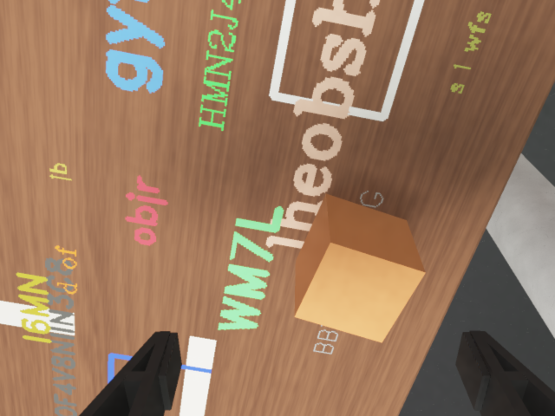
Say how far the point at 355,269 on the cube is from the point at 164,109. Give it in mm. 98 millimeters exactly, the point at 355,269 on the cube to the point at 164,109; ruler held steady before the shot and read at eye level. 98 millimeters.
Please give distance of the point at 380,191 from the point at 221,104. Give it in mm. 76 millimeters.
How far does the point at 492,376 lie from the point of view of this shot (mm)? 134 millimeters.
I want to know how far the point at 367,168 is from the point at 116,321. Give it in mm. 150 millimeters.
